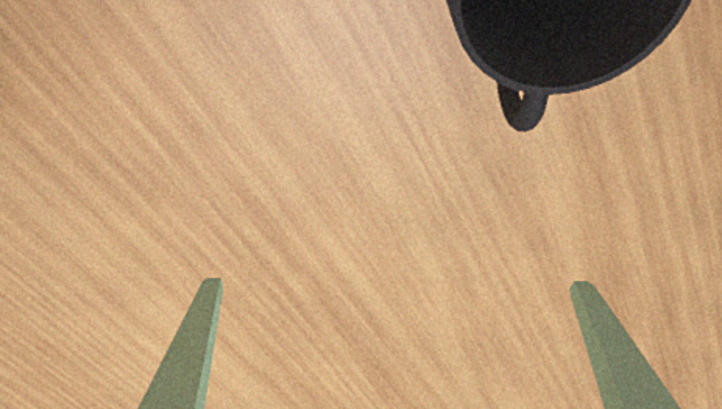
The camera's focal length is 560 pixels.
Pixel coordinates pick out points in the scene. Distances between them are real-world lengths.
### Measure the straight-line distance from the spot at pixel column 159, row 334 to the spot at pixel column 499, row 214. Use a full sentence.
The distance from the spot at pixel column 159, row 334 to the spot at pixel column 499, row 214 is 29.1 cm.

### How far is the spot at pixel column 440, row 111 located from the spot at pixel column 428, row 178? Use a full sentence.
From the spot at pixel column 440, row 111 to the spot at pixel column 428, row 178 it is 4.9 cm.

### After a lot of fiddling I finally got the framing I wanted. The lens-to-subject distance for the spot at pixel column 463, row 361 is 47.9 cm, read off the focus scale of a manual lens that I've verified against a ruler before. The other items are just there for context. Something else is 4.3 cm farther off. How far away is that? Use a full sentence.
That would be 52.2 cm.

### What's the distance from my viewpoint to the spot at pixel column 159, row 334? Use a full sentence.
Measured from the camera, the spot at pixel column 159, row 334 is 46.2 cm away.

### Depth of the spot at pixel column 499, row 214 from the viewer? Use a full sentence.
The distance between the lens and the spot at pixel column 499, row 214 is 37.8 cm.

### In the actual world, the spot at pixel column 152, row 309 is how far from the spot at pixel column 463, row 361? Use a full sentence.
As the crow flies, the spot at pixel column 152, row 309 to the spot at pixel column 463, row 361 is 25.8 cm.

